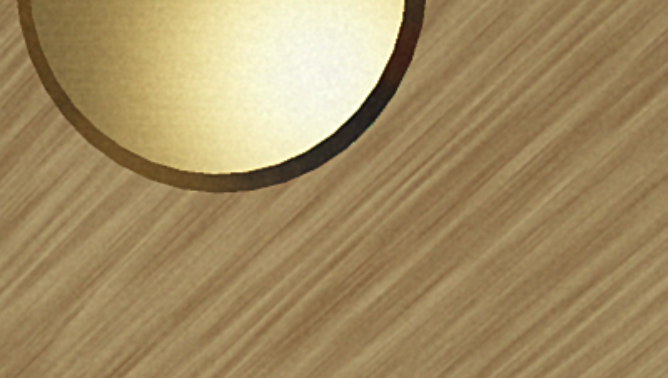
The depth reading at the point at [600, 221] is 257mm.
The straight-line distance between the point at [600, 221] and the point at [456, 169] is 47mm.
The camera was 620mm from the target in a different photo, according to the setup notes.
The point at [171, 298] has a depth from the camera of 261mm.
